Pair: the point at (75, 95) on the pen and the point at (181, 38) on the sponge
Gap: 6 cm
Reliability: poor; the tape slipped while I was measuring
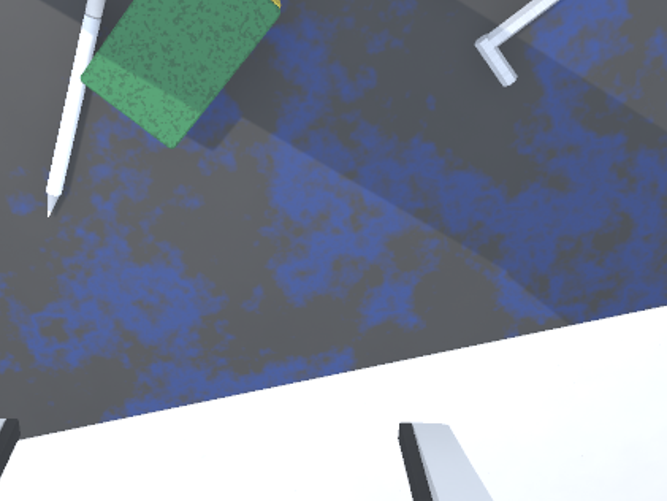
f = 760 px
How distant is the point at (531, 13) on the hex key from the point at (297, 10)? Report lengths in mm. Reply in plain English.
Approximately 115 millimeters.

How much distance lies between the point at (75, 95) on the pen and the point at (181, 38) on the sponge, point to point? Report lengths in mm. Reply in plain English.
Roughly 72 millimeters in a straight line.

